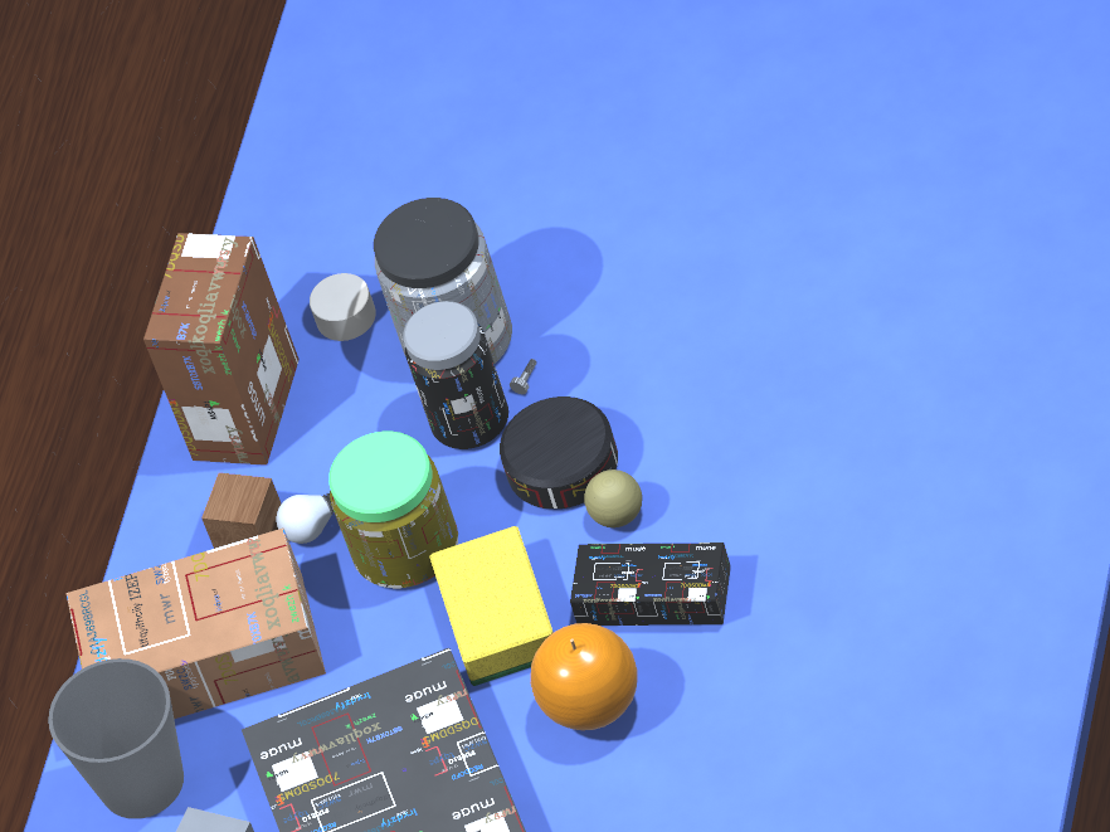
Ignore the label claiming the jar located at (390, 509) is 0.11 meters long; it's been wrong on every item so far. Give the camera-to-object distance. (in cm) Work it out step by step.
Physical span ≈ 11.6 cm
Opposite edges: (366, 436), (418, 583)
Apparent span = √((418 − 366)² + (583 − 436)²) = 156 px
Focal length ≈ 5430 px
Distance from the camera = focal length × physical span ÷ apparent span = 5430 × 11.6 ÷ 156 = 403.8 cm
